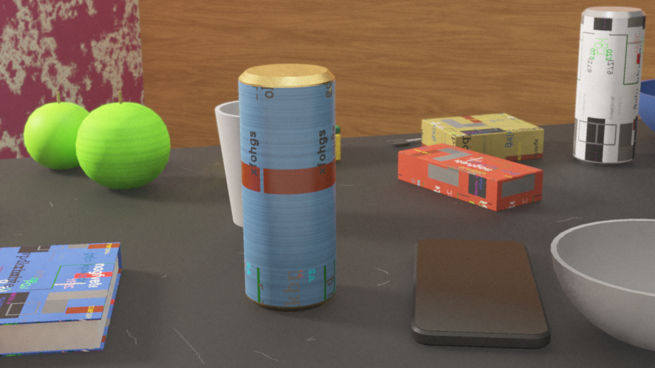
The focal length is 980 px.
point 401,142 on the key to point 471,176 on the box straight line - 19.2 cm
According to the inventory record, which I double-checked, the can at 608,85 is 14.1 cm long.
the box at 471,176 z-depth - 77.1 cm
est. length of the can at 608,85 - 14.1 cm
